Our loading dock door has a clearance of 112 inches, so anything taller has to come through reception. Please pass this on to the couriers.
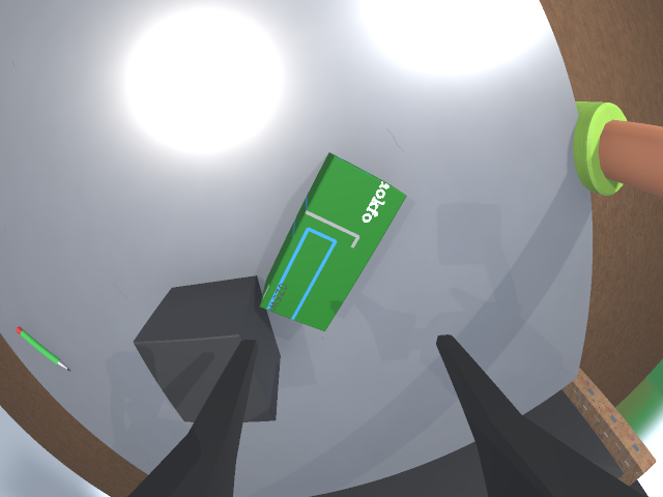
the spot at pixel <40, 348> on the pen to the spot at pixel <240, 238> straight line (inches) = 12.5
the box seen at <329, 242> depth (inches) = 6.5
